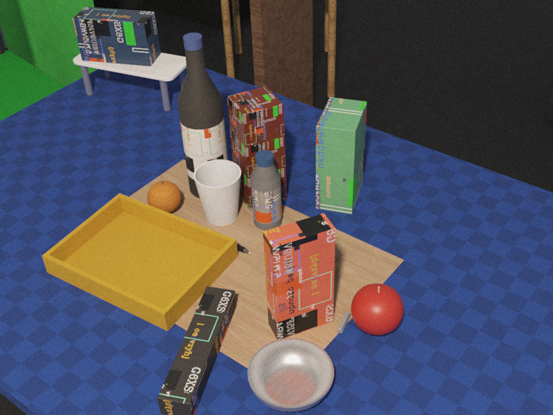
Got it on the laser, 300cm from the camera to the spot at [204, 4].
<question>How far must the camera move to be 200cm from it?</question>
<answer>That would be 100cm.</answer>
